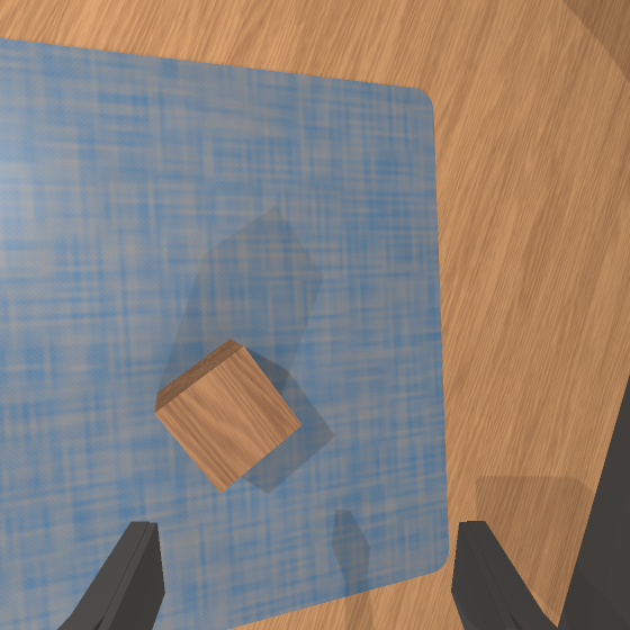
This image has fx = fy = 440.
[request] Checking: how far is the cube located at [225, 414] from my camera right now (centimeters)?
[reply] 21.2 centimetres
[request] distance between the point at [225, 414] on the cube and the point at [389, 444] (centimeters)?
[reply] 13.2 centimetres
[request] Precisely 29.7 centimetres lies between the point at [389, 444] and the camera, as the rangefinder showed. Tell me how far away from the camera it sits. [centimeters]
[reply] 29.7 centimetres
